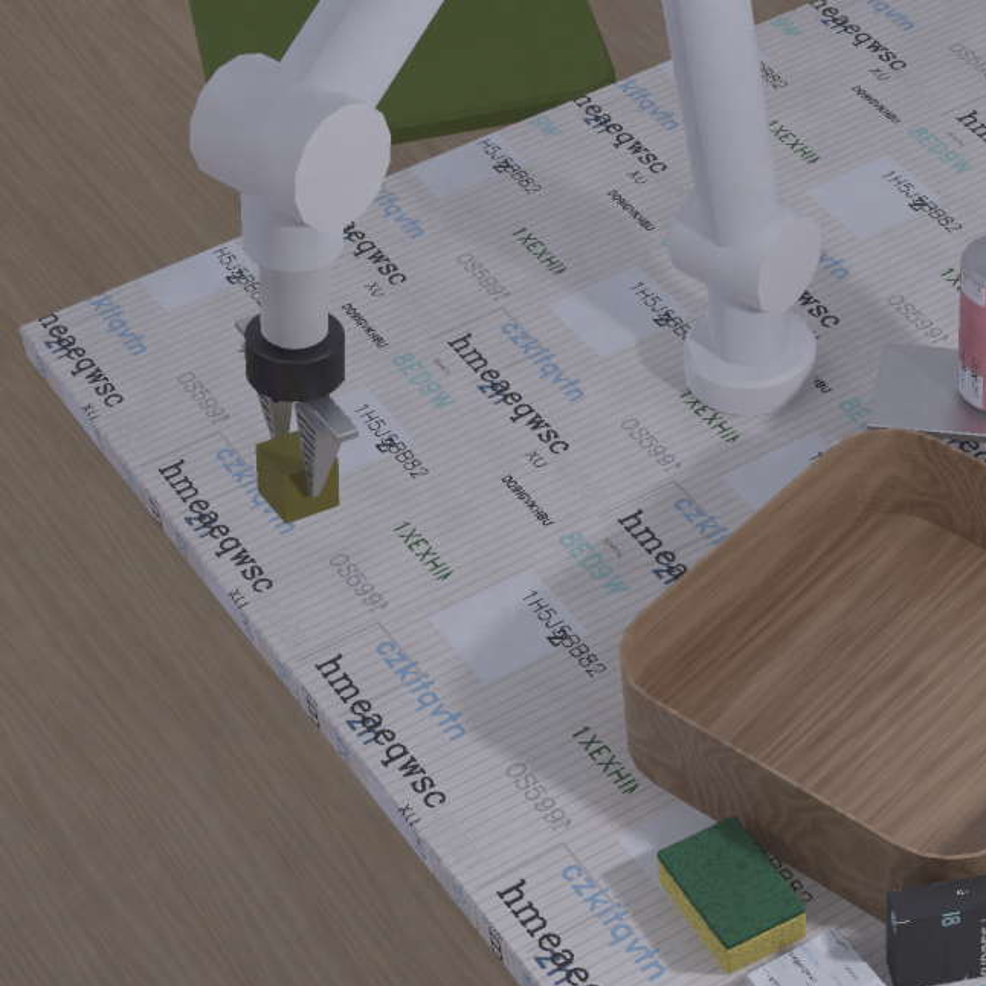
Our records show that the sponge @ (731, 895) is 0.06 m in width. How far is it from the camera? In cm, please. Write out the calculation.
Real span ≈ 6.0 cm (your figure)
Edges: (690, 924), (771, 864)
Apparent span = √((771 − 690)² + (924 − 864)²) = 101 px
Focal length ≈ 2840 px
Depth = focal length × real span ÷ apparent span = 2840 × 6.0 ÷ 101 = 168.7 cm
